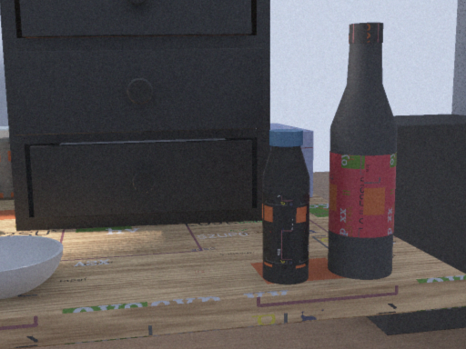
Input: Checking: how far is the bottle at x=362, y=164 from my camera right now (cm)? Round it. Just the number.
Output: 50
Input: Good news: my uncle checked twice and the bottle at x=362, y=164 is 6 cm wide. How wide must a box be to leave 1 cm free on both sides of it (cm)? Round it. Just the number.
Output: 8
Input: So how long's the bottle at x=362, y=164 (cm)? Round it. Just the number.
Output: 24
